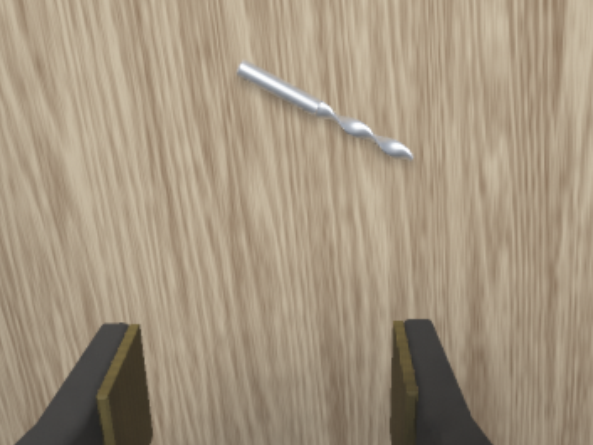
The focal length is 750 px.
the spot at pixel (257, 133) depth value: 24.8 cm.
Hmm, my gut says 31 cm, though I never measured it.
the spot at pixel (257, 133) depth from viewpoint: 24.8 cm.
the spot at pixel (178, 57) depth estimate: 24.1 cm.
